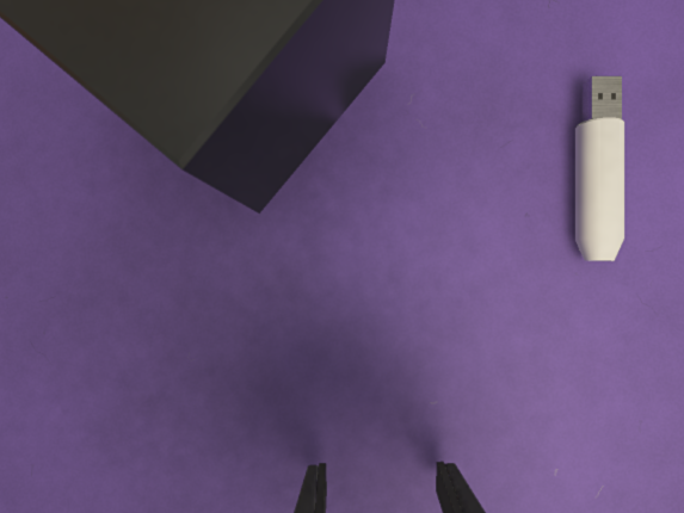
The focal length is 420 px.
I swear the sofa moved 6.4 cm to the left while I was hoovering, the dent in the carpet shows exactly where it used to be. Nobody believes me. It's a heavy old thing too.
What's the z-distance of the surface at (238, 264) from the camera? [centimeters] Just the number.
12.6
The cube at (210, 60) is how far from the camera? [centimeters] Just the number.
6.8
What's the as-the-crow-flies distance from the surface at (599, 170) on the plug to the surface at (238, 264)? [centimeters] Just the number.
10.5
